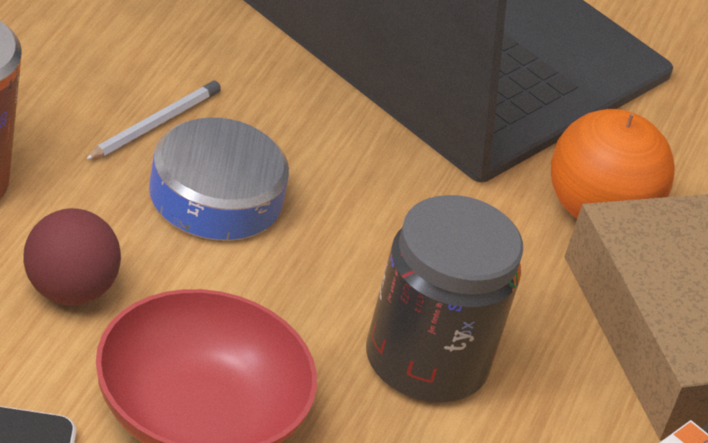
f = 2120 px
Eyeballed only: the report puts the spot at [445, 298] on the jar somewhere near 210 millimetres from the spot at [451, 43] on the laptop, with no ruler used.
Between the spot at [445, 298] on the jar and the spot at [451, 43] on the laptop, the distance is 208 millimetres.
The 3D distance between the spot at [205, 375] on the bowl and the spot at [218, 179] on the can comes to 140 millimetres.
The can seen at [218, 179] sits 1302 millimetres from the camera.
